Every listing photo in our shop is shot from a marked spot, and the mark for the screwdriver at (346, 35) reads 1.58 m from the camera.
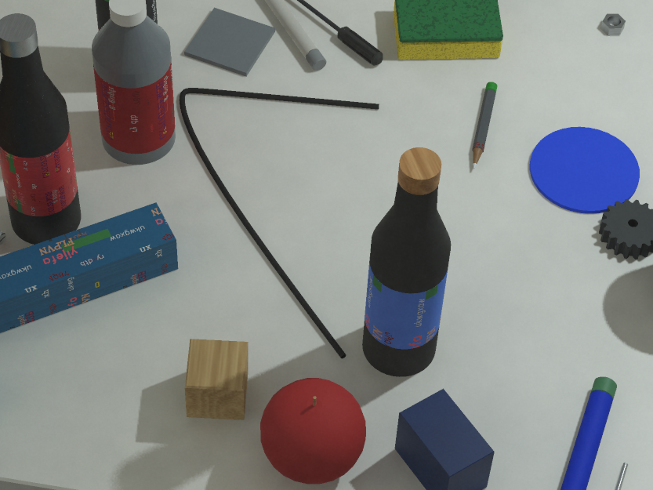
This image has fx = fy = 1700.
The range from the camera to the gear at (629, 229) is 1.45 m.
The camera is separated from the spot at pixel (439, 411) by 1.29 m.
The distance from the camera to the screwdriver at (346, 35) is 1.58 m.
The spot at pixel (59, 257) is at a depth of 1.38 m.
